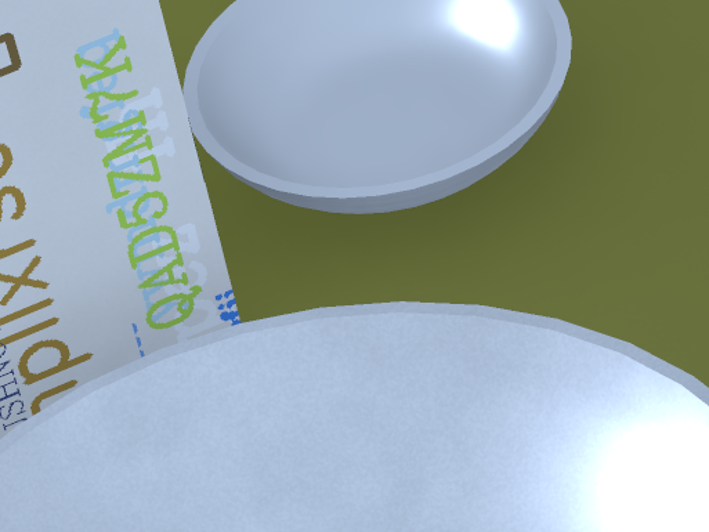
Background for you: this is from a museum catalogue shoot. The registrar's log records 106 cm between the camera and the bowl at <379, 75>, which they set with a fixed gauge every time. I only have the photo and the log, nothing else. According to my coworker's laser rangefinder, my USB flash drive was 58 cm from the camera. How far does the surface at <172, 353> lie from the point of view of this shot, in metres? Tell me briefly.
That's 0.952 meters.
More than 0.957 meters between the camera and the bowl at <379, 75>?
Yes.
